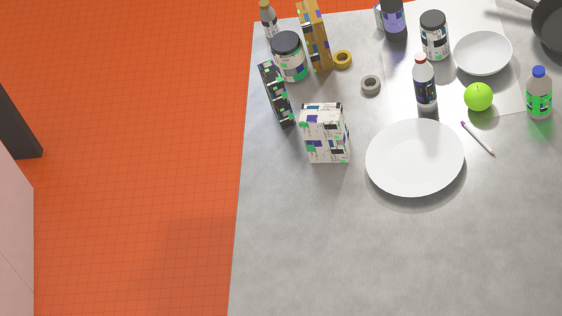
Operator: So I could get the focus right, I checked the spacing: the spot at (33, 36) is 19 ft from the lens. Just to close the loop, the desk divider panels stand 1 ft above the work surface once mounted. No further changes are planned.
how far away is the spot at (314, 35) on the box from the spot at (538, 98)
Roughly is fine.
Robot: 3 ft.
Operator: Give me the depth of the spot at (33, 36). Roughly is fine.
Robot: 19 ft.
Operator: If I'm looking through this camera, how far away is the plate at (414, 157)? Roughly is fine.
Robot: 12 ft.
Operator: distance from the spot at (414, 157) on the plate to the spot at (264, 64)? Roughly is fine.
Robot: 2 ft.
